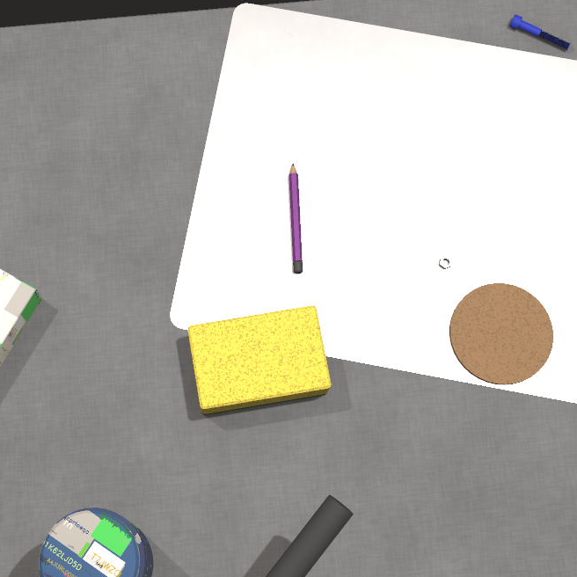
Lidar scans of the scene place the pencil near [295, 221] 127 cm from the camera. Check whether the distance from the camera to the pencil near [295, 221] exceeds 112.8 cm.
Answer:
Yes.
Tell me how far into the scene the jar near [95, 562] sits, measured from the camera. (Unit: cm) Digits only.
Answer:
103.1
